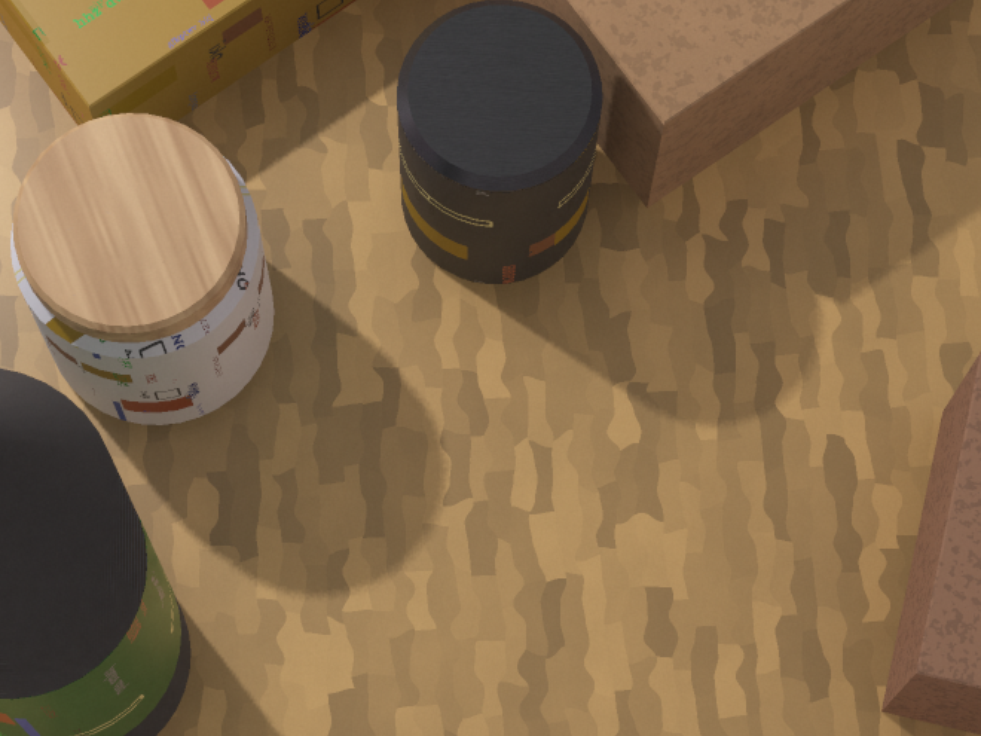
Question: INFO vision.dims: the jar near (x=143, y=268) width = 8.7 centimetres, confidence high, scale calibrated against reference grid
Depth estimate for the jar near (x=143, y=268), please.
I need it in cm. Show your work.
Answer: True span ≈ 8.7 cm (from the question)
Edge pixels: (36, 320), (256, 215)
Span in the image = sqrt((256 - 36)^2 + (320 - 215)^2) = 244 px
Focal length ≈ 2710 px
Depth = focal length * true span / span in the image = 2710 * 8.7 / 244 = 96.6 cm
